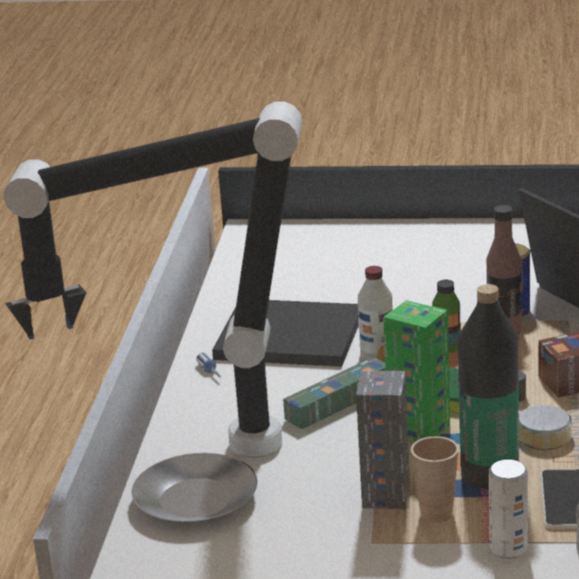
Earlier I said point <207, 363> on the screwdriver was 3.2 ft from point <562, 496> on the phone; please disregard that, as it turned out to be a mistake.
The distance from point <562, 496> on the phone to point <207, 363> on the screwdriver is 2.3 ft.
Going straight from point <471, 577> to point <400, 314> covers 1.5 ft.
